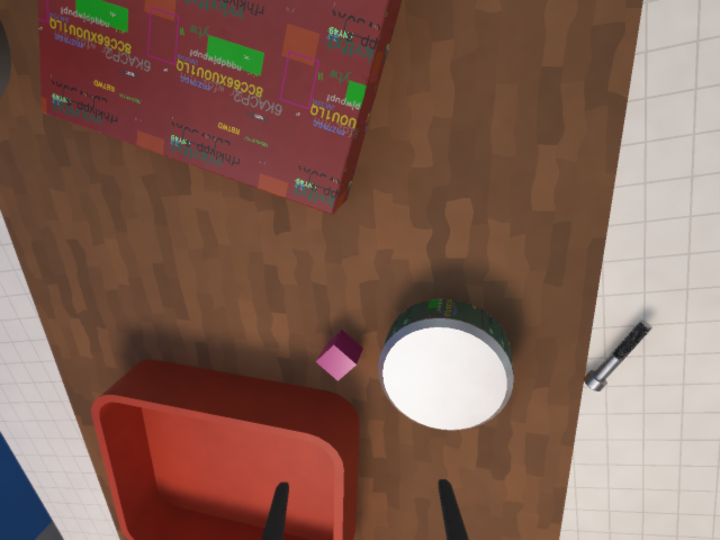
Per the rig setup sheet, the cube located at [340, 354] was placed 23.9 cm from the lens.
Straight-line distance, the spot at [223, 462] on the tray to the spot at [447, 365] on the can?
It comes to 18.3 cm.

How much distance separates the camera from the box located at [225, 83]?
The depth is 18.8 cm.

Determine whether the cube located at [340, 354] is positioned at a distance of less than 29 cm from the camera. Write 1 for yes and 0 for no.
1

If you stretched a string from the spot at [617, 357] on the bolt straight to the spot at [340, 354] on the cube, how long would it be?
Straight line: 13 cm.

